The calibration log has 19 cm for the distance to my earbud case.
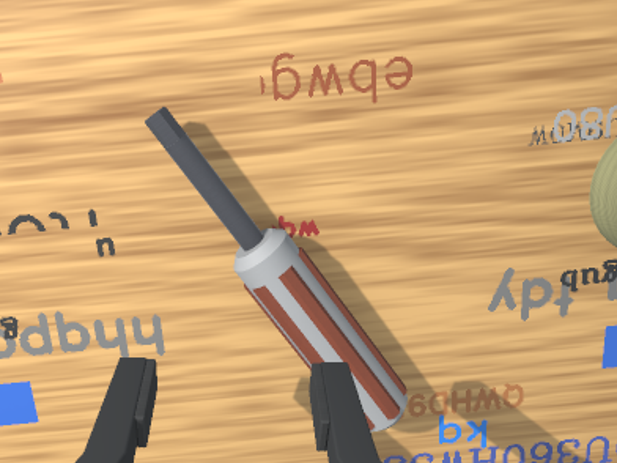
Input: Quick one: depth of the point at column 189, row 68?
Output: roughly 16.6 cm
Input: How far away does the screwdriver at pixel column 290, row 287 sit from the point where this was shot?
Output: roughly 17 cm
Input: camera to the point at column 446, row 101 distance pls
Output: roughly 18.1 cm
